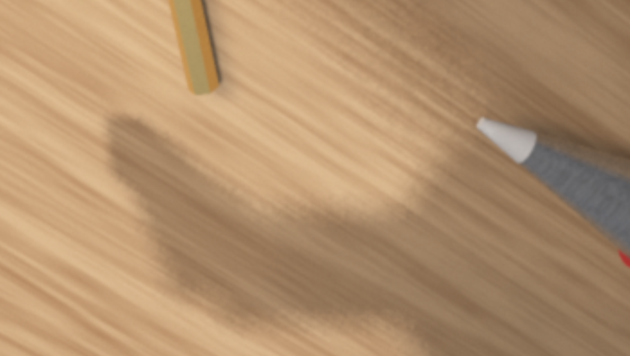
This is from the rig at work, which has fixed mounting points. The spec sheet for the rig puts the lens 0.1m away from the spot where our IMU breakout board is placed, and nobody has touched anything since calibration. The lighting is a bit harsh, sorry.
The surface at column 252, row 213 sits 0.22m from the camera.
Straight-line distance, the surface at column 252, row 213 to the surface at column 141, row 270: 0.023m.
